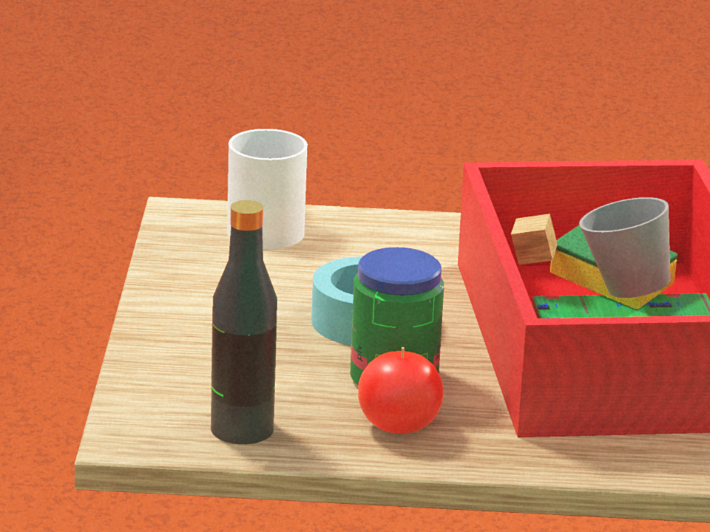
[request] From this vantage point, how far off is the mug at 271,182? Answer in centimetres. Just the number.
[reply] 276
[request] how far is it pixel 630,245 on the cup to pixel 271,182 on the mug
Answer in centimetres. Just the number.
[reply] 45
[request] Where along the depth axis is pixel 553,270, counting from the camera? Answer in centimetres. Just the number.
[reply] 265
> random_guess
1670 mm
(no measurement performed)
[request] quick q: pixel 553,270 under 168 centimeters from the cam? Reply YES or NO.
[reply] NO
